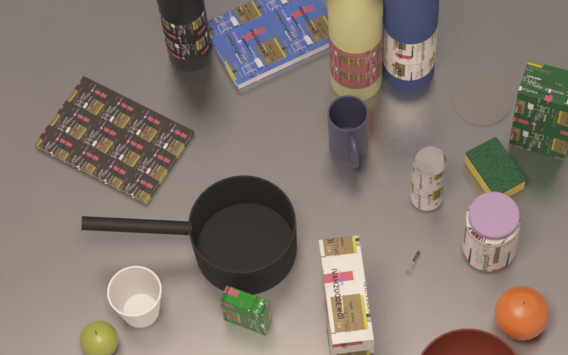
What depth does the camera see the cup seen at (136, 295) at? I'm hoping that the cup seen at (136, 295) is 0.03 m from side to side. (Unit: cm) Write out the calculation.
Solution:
Physical size ≈ 9.3 cm
Endpoints: (117, 273), (157, 315)
Size in pixels = √((157 - 117)² + (315 - 273)²) = 58 px
Focal length ≈ 1610 px
Distance from the camera = focal length × physical size / size in pixels = 1610 × 9.3 / 58 = 258.2 cm
